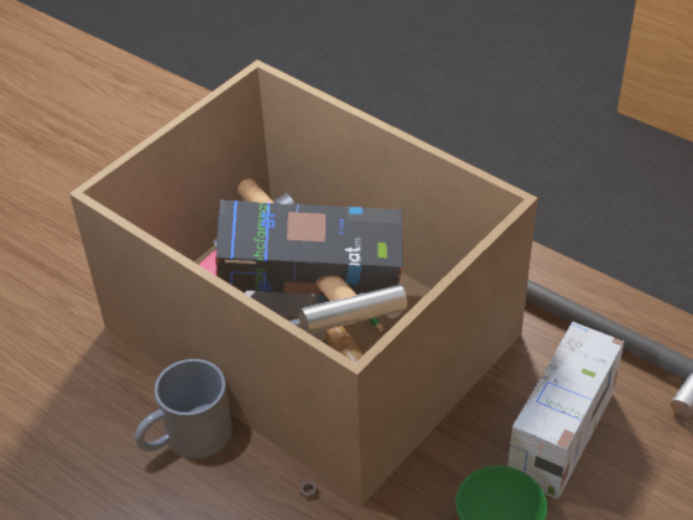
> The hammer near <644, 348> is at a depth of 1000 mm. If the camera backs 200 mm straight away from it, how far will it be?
That comes to 1200 mm.
